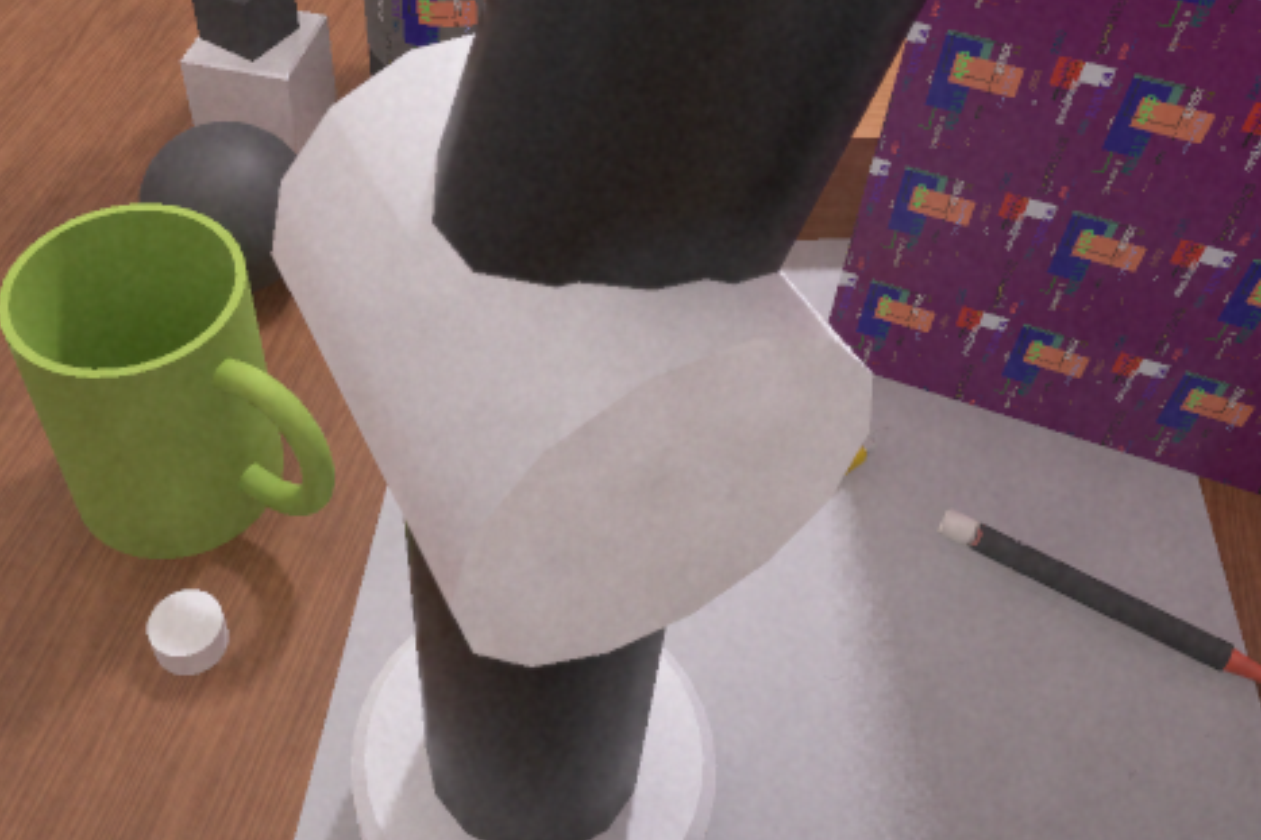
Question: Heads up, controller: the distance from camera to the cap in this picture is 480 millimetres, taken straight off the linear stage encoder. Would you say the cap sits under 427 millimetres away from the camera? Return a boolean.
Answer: false

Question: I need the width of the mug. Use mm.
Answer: 85 millimetres

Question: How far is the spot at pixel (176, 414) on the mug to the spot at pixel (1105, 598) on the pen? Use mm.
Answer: 368 millimetres

